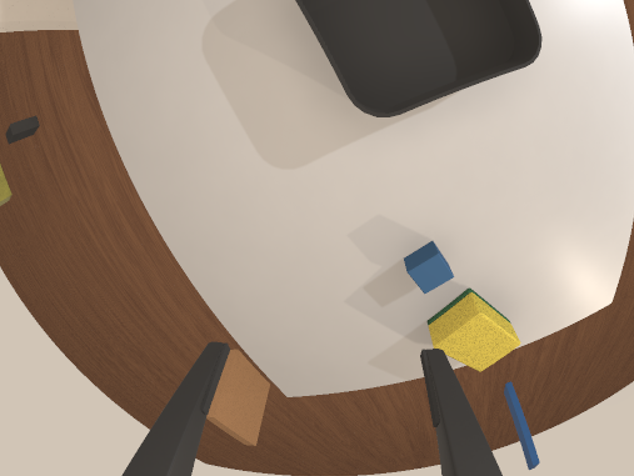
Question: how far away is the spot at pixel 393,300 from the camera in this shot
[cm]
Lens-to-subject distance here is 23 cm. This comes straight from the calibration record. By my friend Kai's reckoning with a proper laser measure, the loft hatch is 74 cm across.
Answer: 23 cm.

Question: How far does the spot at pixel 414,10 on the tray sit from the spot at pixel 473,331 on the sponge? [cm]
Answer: 23.4 cm.

